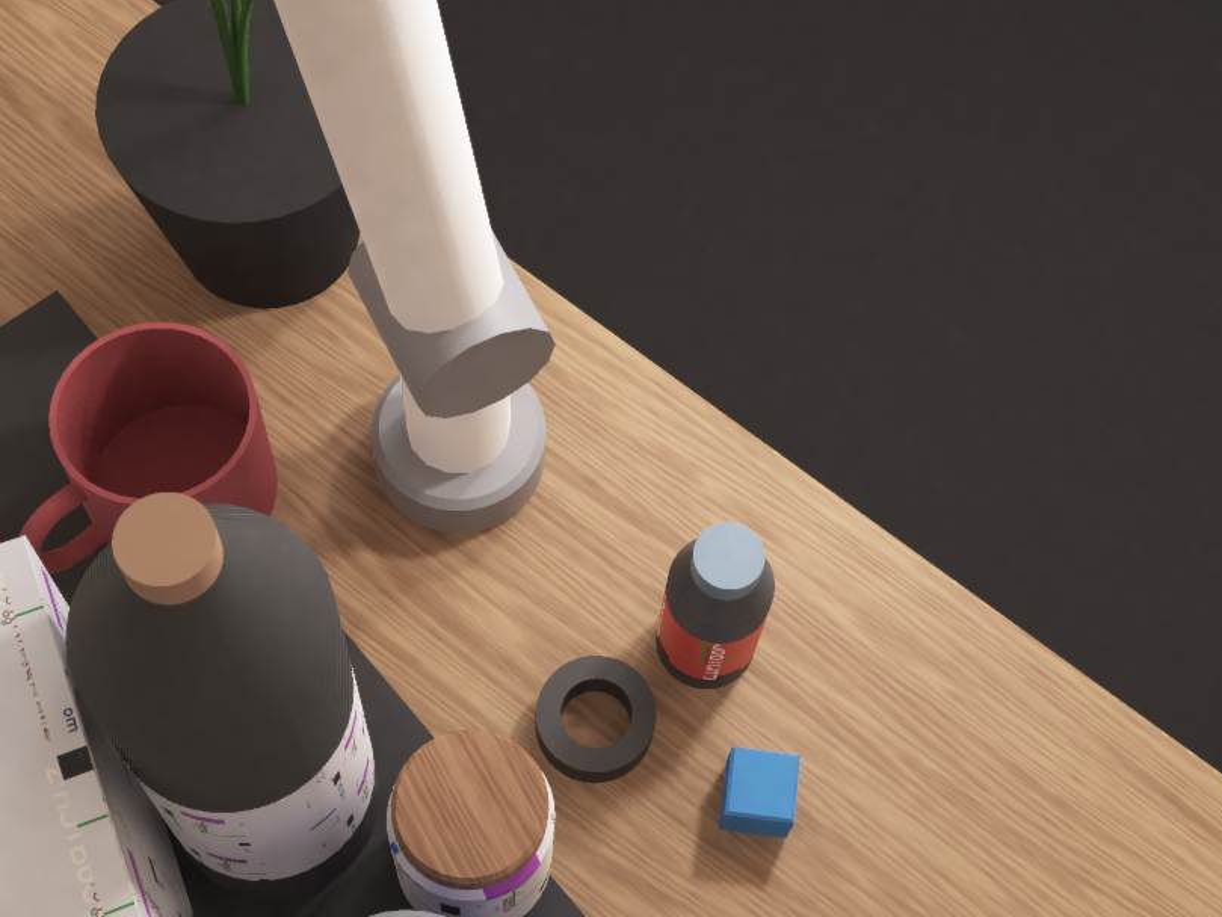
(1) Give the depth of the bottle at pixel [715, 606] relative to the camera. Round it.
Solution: 0.82 m.
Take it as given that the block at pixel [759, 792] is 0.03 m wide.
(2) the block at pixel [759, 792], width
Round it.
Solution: 0.03 m.
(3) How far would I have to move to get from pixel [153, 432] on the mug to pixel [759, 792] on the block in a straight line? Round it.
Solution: 0.32 m.
